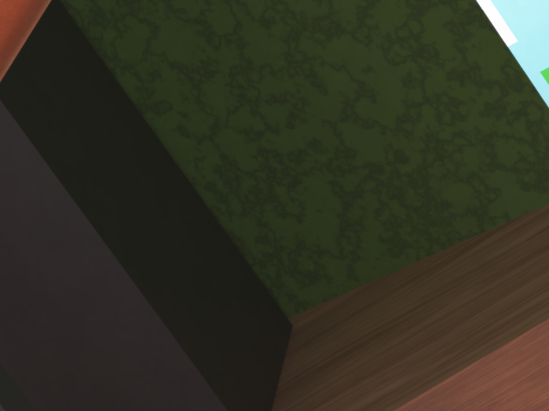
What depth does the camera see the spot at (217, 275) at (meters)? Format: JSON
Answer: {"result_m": 4.15}
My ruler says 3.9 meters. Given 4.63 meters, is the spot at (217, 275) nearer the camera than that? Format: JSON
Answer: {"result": true}
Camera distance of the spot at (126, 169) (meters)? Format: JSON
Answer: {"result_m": 3.79}
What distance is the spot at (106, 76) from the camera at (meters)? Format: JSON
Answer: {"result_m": 3.97}
